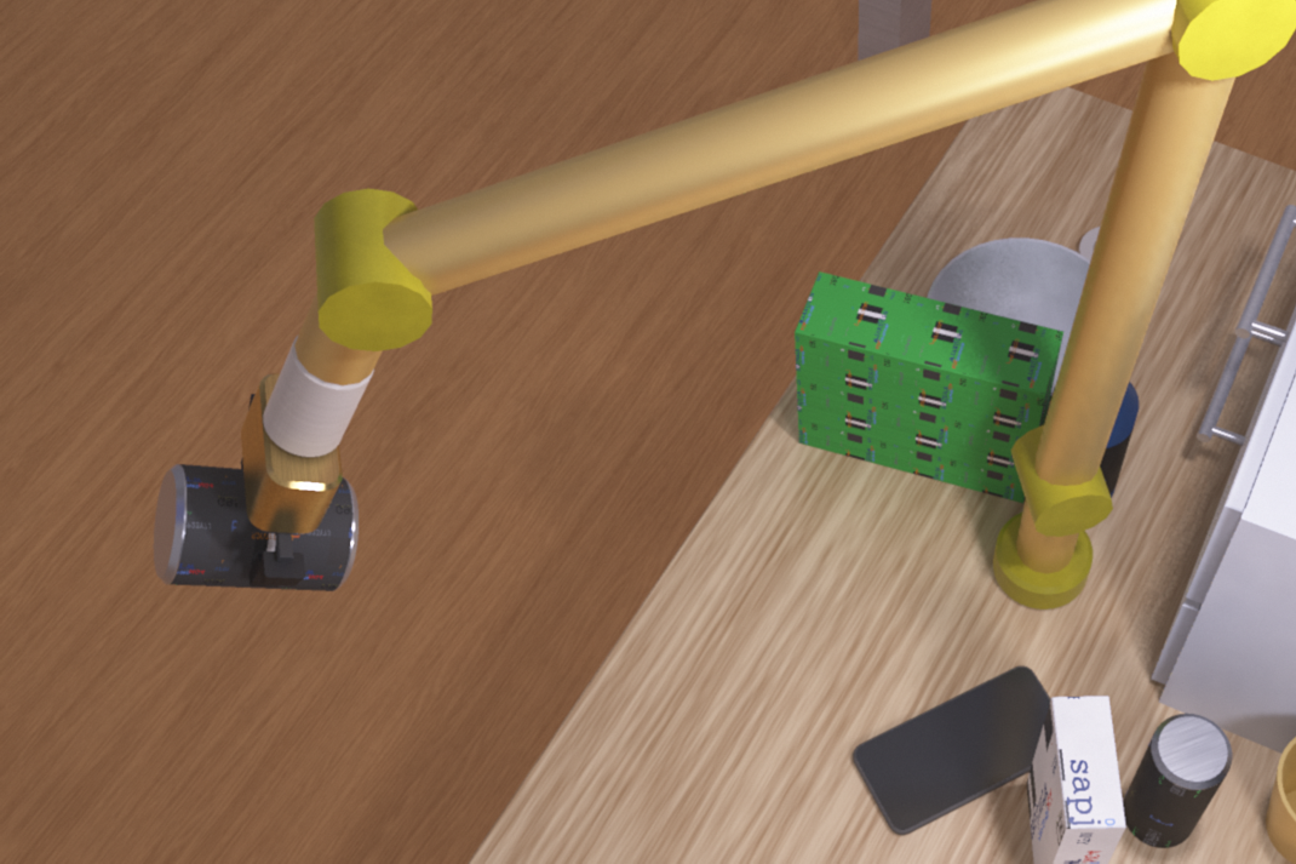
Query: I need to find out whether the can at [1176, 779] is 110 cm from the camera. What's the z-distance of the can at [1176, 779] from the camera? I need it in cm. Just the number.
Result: 102.5
